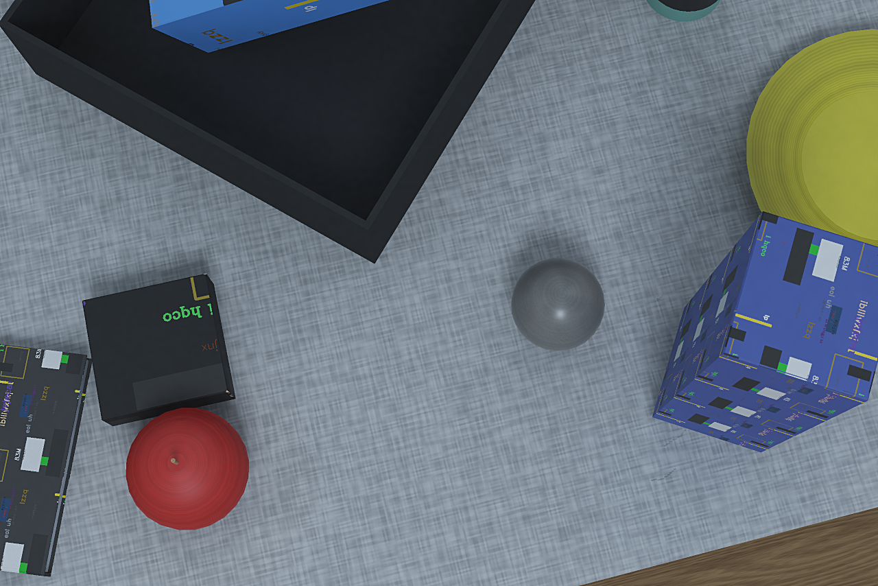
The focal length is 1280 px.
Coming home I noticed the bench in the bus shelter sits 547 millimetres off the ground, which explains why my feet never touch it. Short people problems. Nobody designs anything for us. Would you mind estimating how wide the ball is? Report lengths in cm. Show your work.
Distance ≈ 76.2 cm
Opposite edges: (524, 271), (590, 337)
Apparent size = √((590 - 524)² + (337 - 271)²) = 93 px
True size = distance × apparent size / focal length = 76.2 × 93 / 1280 = 5.5 cm
